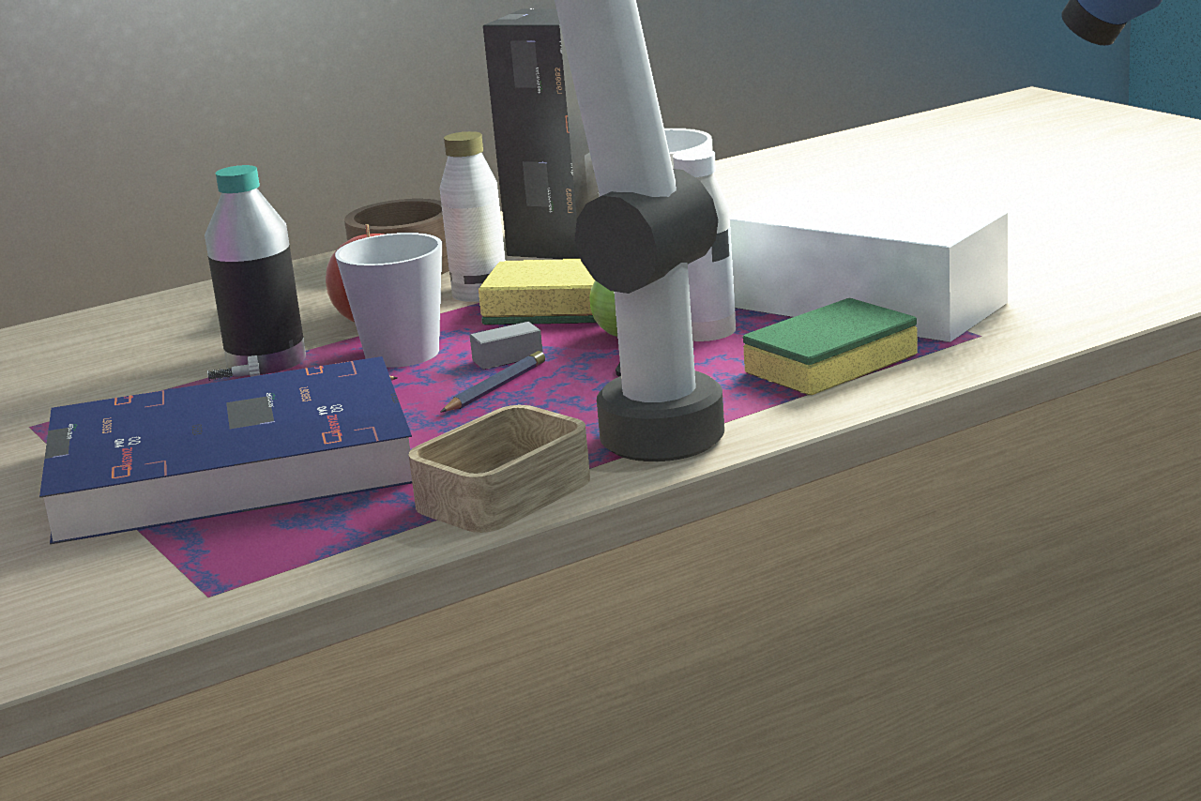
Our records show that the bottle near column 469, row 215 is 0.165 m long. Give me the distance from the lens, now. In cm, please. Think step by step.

Physical size = 16.5 cm (given)
Opposite edges: (462, 133), (479, 286)
Apparent size = √((479 - 462)² + (286 - 133)²) = 154 px
Focal length ≈ 1820 px
Depth = focal length · physical size / apparent size = 1820 · 16.5 / 154 = 195.0 cm
